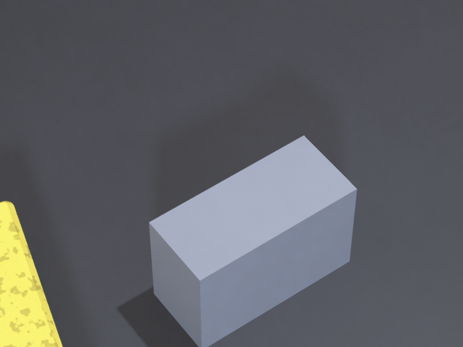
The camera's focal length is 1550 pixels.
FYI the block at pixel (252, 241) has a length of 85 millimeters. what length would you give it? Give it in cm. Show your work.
Physical size = 8.5 cm (given)
Answer: 8.5 cm
